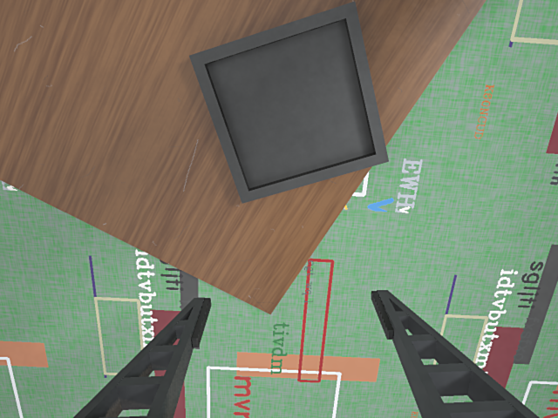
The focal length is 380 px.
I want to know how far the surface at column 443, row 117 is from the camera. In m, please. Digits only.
0.258
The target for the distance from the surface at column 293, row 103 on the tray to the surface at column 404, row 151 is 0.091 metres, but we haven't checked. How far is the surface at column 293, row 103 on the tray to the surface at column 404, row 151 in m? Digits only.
0.086
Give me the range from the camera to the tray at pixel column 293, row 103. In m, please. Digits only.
0.252
